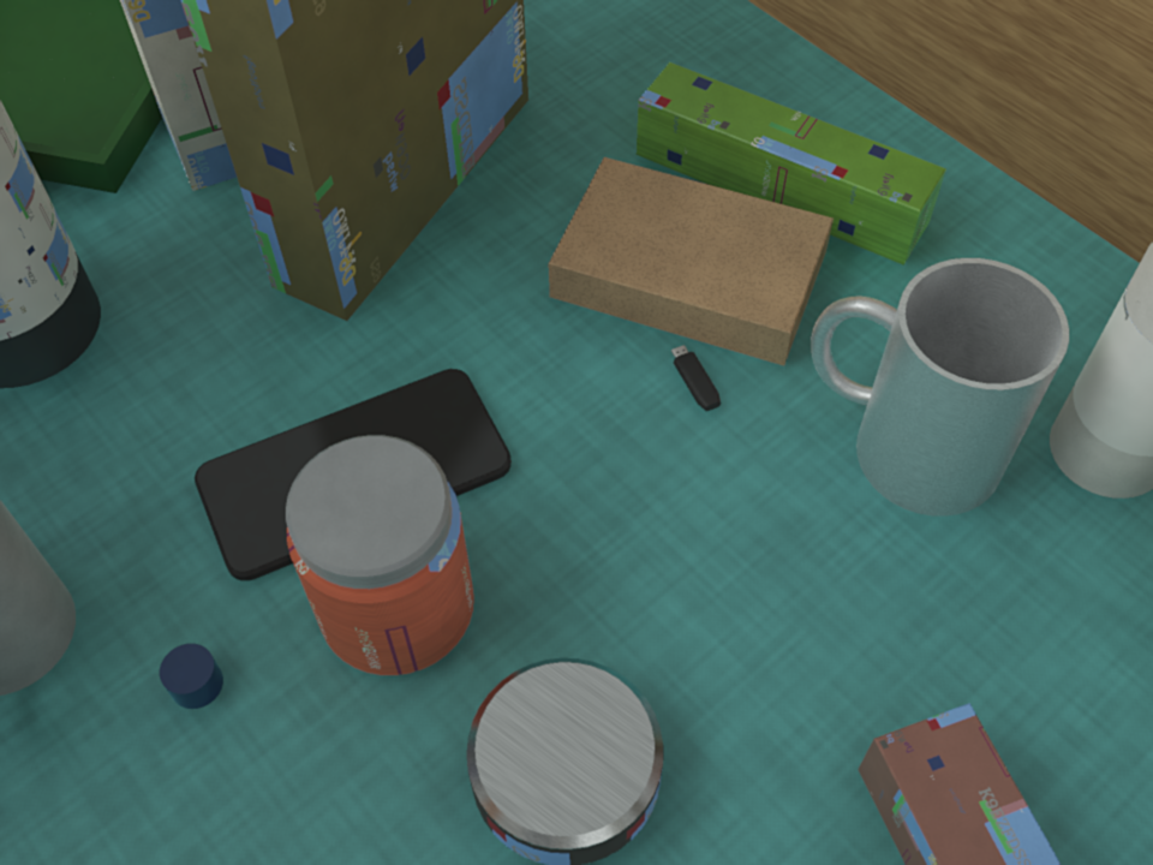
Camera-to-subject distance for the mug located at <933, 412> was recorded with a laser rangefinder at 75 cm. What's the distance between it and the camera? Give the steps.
Depth ~ 75.0 cm (as stated)
So the depth is 75.0 cm.
